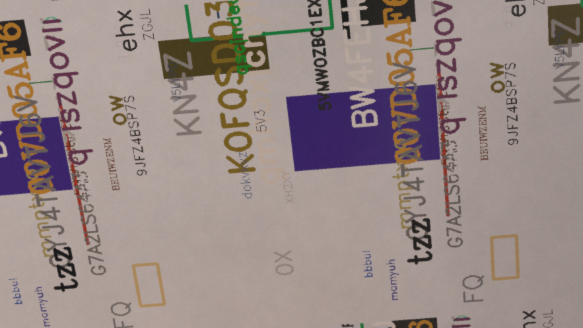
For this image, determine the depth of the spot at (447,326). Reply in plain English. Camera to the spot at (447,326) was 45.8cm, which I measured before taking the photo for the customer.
No need to estimate: it's 45.8cm.
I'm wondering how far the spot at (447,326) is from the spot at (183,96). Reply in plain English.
It comes to 11.7cm.
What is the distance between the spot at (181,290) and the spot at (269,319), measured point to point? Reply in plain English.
It comes to 3.1cm.
